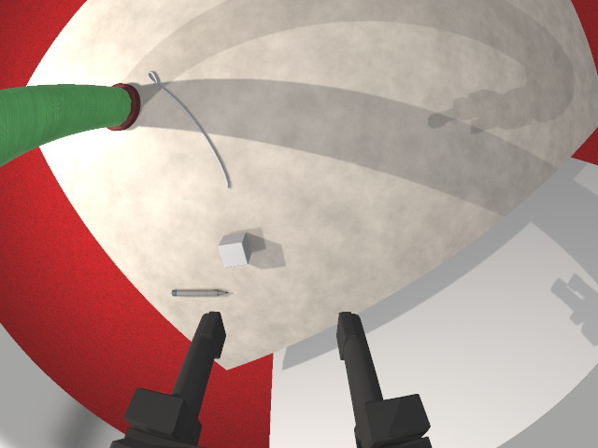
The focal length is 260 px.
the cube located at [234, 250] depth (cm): 42.8
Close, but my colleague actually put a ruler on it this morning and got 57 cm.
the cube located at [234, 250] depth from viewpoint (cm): 57
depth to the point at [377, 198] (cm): 59.7
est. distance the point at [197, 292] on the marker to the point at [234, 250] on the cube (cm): 21.3
